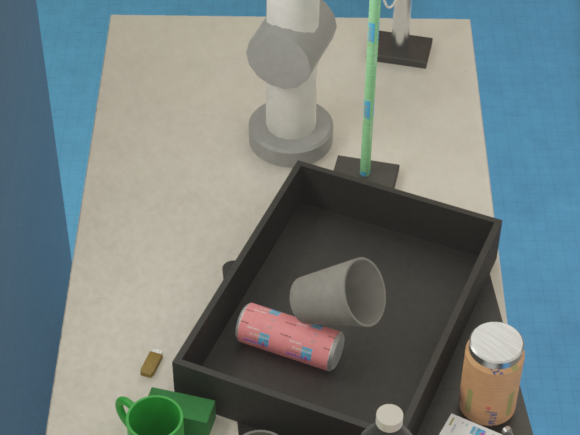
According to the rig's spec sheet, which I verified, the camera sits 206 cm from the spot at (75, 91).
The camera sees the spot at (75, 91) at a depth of 206 cm.
